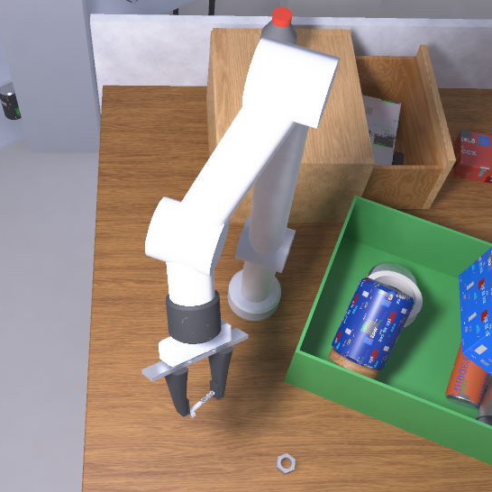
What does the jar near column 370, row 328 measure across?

8.2 cm

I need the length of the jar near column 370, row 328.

13.2 cm

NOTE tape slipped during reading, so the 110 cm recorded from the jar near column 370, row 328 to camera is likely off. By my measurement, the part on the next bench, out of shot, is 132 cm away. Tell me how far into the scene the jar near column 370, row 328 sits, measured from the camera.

105 cm

